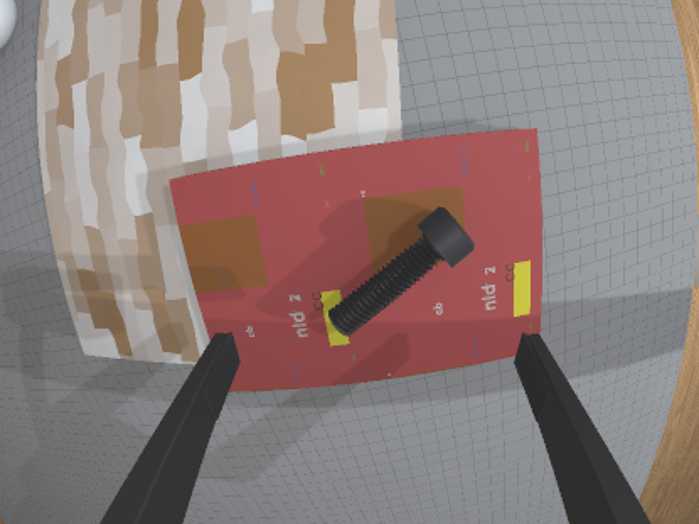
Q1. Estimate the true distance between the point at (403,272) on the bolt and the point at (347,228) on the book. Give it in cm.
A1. Around 3.4 cm, point to point.

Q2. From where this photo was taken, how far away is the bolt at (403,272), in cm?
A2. I'd estimate 16.3 cm.

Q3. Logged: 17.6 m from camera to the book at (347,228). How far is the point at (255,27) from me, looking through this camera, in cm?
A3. 15.8 cm.

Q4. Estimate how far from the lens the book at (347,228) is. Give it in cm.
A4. It looks closer to 17.6 cm, so I'd double-check that 17.6 m.

